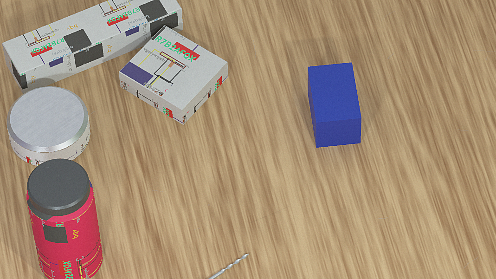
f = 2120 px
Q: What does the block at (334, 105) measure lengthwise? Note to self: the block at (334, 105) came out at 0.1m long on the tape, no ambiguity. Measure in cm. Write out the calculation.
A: Actual size ≈ 10.0 cm, as given
So the length is 10.0 cm.
